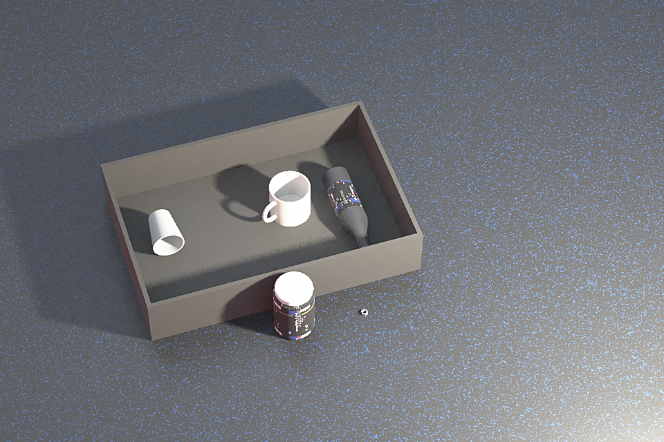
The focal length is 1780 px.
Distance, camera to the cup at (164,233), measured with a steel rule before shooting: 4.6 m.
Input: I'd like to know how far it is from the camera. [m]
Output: 4.6
